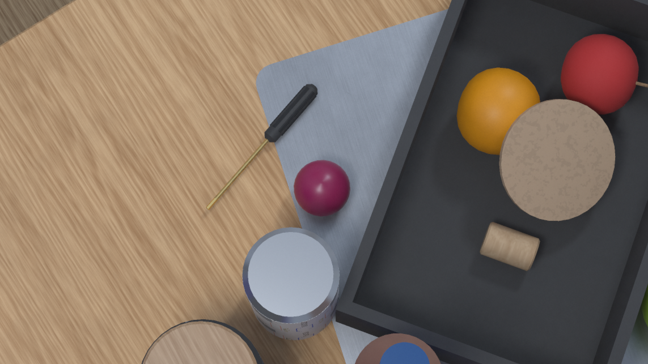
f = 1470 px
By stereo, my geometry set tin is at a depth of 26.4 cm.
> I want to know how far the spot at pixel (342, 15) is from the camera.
Estimated at 116.3 cm.
